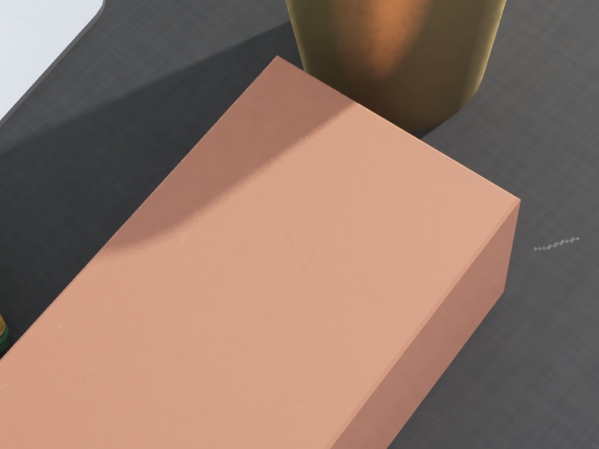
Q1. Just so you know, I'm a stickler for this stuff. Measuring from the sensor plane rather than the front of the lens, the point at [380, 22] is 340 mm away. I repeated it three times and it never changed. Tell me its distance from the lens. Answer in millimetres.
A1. 340

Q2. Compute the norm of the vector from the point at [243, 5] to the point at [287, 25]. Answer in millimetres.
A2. 16

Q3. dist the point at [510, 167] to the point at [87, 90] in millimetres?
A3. 130

